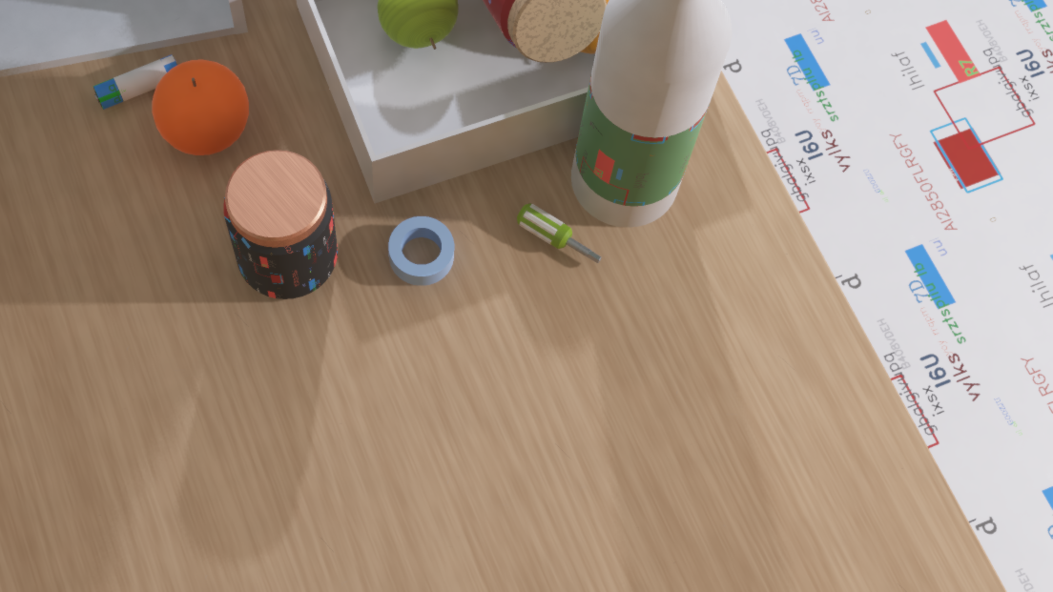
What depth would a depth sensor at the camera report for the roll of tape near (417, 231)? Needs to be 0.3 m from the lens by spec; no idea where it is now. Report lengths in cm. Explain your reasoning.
True span ≈ 5.0 cm
Edges: (389, 251), (453, 251)
Span in the image = 453 − 389 = 64 px
Focal length ≈ 1530 px
Depth = focal length × true span / span in the image = 1530 × 5.0 / 64 = 119.5 cm
